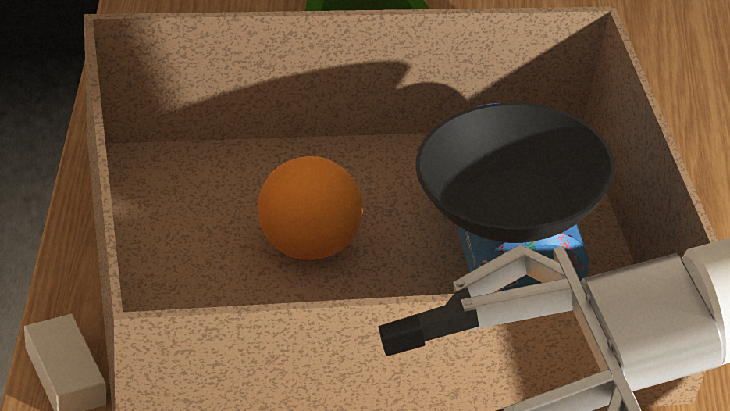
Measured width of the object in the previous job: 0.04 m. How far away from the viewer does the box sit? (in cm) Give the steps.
Real size ≈ 3.6 cm
Edges: (39, 377), (90, 353)
Size in pixels = √((90 − 39)² + (377 − 353)²) = 56 px
Focal length ≈ 1700 px
Depth = focal length × real size ÷ size in pixels = 1700 × 3.6 ÷ 56 = 109.3 cm
